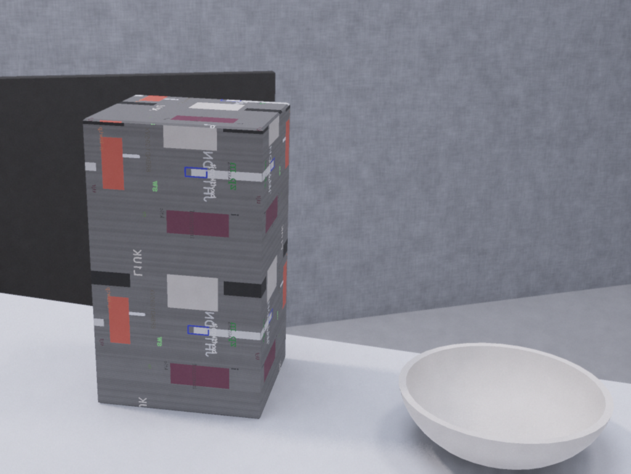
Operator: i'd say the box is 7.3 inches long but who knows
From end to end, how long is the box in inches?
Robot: 5.3 inches.
